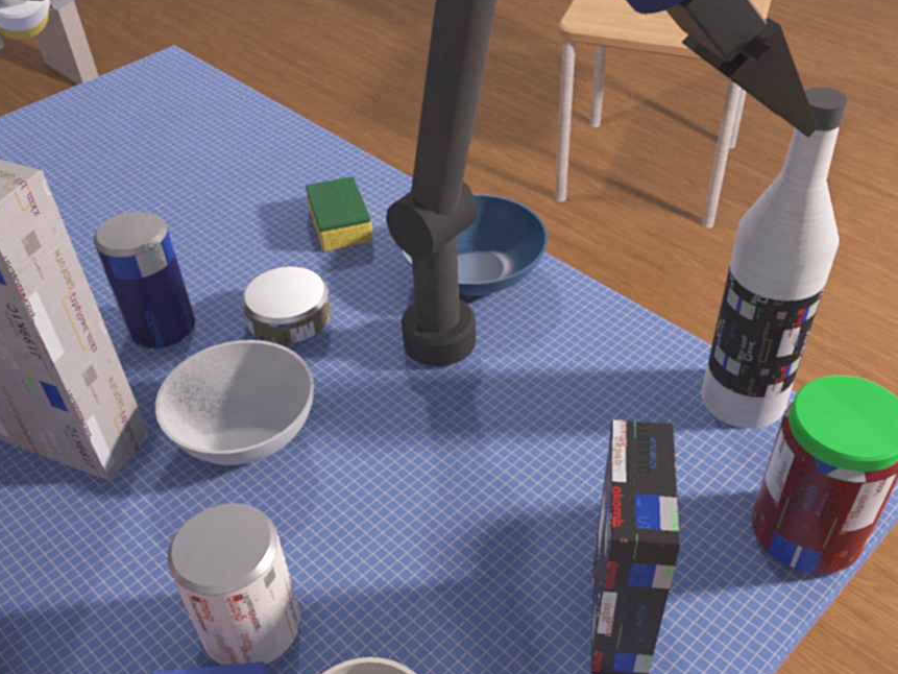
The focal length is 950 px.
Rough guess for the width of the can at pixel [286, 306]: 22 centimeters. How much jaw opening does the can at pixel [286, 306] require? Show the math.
Depth ≈ 92.1 cm
Edge pixels: (246, 316), (327, 295)
Span in the image = √((327 - 246)² + (316 - 295)²) = 84 px
Real span = depth × span in the image / focal length = 92.1 × 84 / 950 = 8.1 cm
